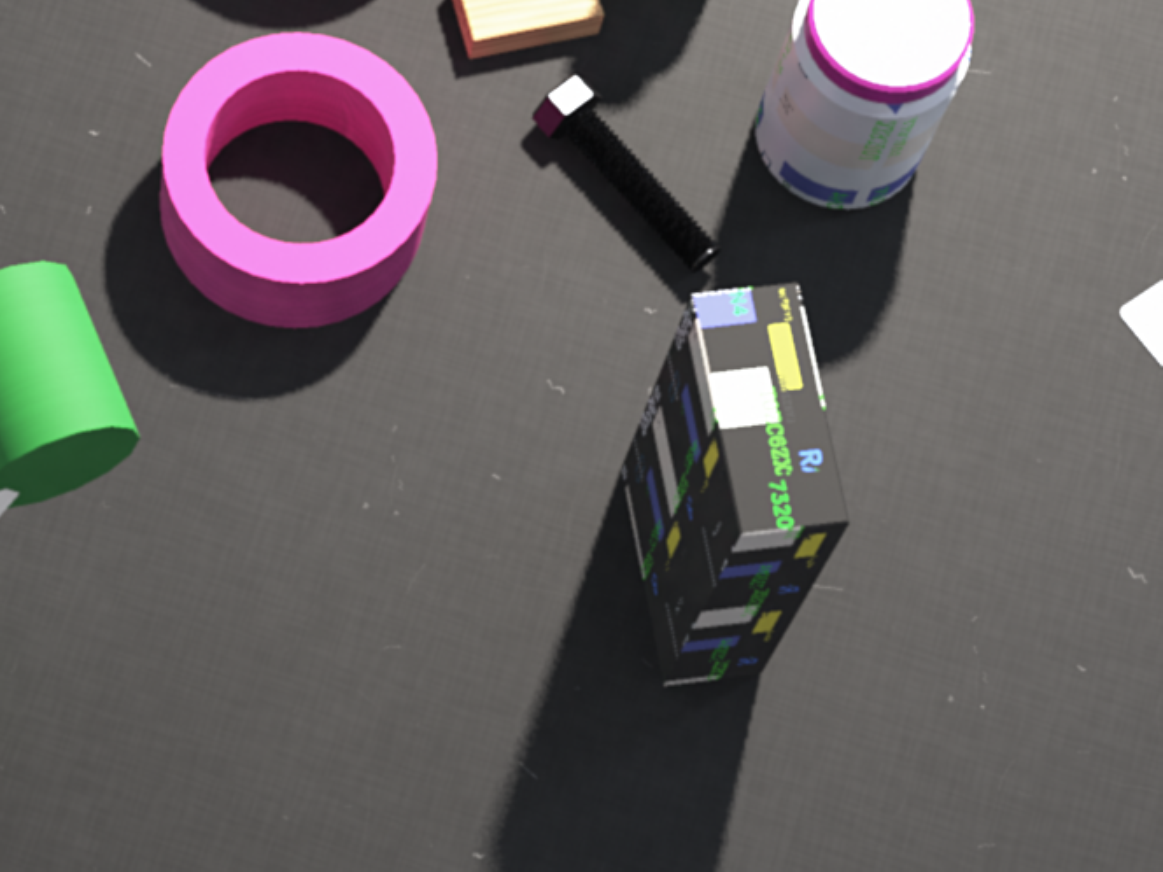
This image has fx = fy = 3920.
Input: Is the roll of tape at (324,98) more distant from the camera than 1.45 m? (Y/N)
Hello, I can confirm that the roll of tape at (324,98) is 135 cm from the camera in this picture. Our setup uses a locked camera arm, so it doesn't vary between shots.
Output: N
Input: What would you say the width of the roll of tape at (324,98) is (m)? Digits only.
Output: 0.09
